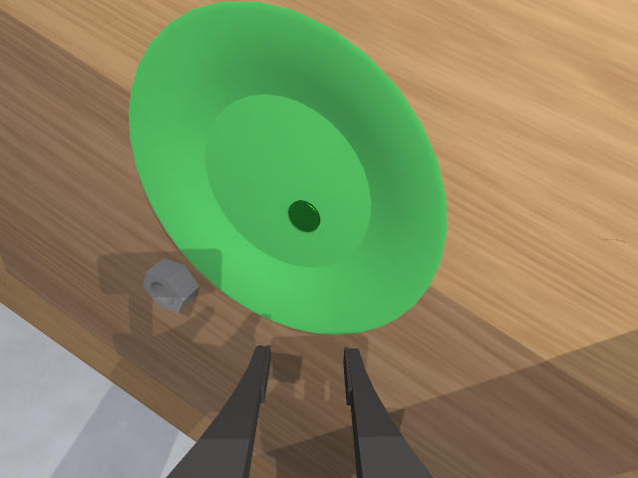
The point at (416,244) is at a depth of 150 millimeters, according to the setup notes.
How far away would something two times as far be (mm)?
300 millimeters
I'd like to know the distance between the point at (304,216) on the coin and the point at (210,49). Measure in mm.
78 millimeters
